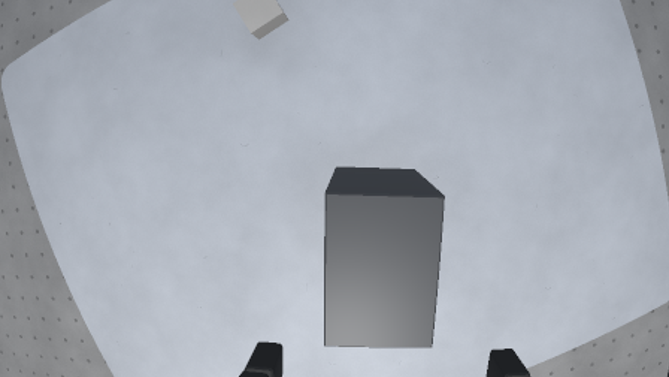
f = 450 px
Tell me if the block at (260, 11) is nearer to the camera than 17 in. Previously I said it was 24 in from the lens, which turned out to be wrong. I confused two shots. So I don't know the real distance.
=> Yes.
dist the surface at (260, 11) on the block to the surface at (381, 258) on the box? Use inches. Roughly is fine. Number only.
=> 6
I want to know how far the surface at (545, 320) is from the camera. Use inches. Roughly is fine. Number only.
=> 11
